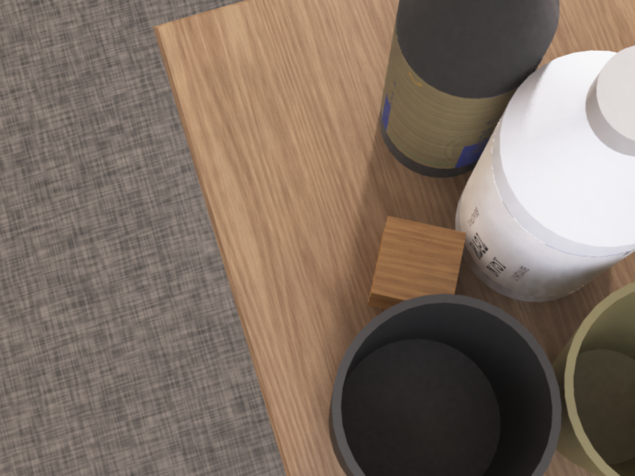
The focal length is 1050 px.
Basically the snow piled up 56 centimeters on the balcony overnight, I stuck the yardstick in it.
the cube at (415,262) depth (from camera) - 43 centimeters.
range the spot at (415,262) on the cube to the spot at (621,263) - 10 centimeters.
